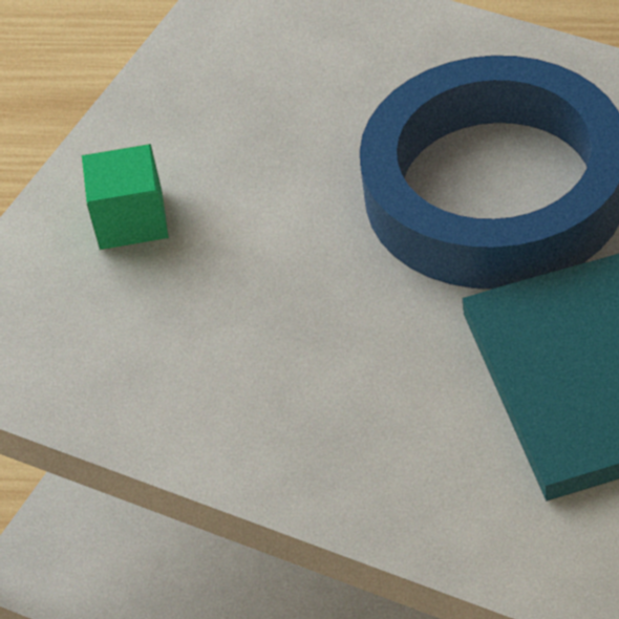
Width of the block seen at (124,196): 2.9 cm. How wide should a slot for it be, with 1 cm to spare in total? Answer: 3.9 cm
